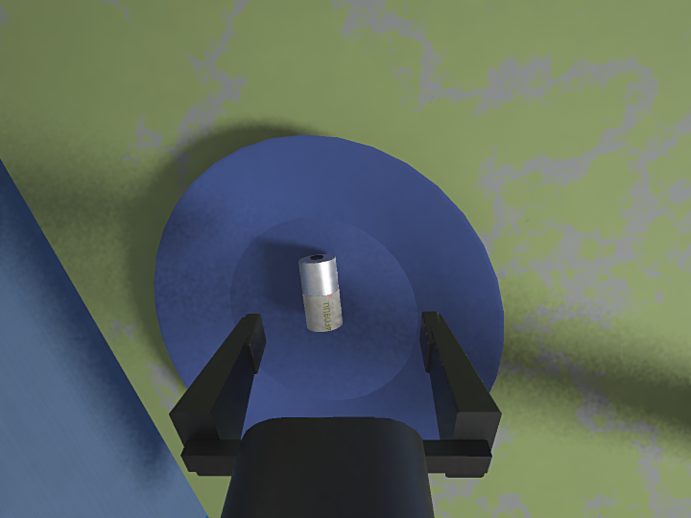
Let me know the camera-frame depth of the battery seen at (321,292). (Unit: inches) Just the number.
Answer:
10
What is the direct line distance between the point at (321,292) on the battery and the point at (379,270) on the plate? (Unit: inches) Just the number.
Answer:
2
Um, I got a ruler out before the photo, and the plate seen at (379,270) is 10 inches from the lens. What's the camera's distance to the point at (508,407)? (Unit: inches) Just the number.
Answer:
10
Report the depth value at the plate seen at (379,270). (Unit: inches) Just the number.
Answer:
10
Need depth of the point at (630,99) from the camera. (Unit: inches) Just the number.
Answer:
8
